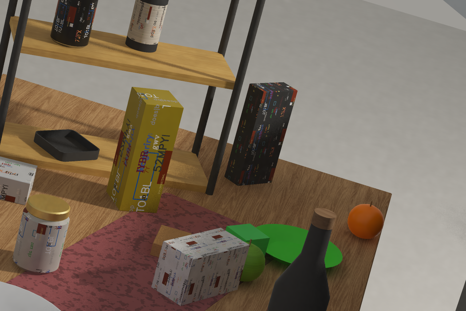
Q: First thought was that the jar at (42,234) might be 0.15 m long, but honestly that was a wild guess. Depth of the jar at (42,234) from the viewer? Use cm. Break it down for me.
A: Real size ≈ 11.9 cm
Edge pixels: (32, 273), (51, 195)
Size in pixels = √((51 − 32)² + (273 − 195)²) = 80 px
Focal length ≈ 1630 px
Depth = focal length × real size / size in pixels = 1630 × 11.9 / 80 = 242.5 cm
